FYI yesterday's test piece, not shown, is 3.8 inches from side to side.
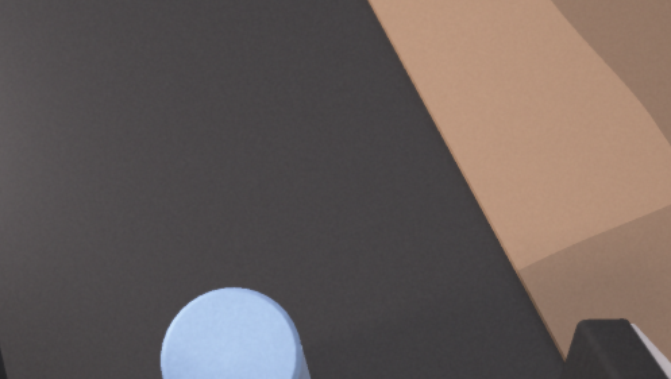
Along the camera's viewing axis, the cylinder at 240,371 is 4.5 inches out.
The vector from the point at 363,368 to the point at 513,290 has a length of 1.5 inches.
